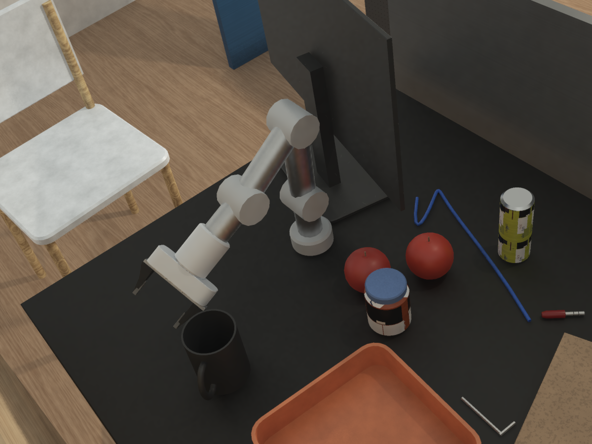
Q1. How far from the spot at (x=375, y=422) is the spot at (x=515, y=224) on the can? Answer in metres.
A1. Around 0.386 m

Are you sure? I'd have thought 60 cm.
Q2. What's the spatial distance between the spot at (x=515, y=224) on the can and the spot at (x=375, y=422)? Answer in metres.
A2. Around 0.386 m

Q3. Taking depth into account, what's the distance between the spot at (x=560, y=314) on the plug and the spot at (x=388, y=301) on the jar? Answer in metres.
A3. Around 0.276 m

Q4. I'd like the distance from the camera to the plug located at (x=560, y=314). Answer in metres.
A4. Around 1.212 m

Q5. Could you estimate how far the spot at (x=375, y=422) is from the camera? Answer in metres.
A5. Around 1.14 m

